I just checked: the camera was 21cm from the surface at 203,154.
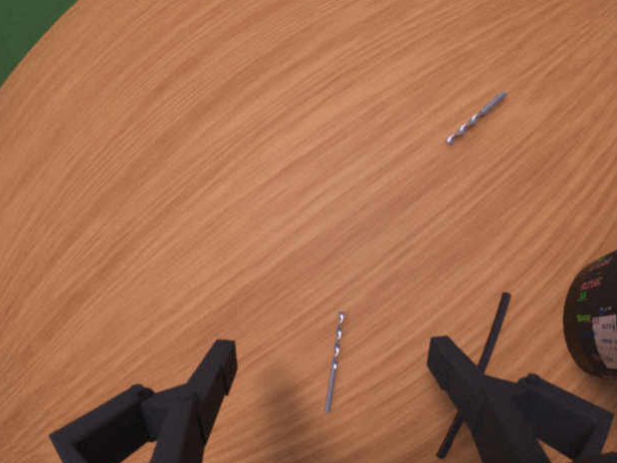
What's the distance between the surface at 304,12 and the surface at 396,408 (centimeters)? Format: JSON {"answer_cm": 28.3}
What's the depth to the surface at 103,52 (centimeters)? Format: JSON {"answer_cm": 32.3}
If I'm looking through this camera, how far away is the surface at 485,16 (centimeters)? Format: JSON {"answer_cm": 18.7}
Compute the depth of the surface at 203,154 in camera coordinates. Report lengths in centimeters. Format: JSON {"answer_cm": 21}
